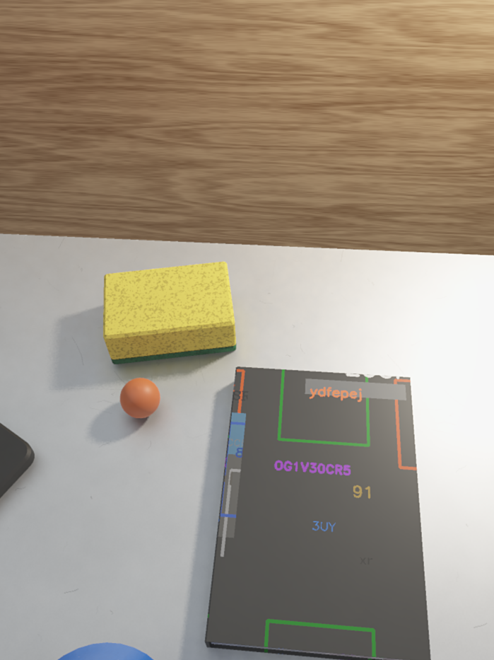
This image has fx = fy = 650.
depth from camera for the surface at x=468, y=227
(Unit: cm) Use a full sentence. The z-distance from the camera to the surface at x=468, y=227 is 84.9 cm.
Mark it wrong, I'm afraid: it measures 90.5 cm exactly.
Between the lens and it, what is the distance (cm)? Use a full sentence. The z-distance from the camera to the surface at x=468, y=227 is 90.5 cm.
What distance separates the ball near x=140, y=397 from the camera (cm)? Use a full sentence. The range from the camera to the ball near x=140, y=397 is 46.7 cm.
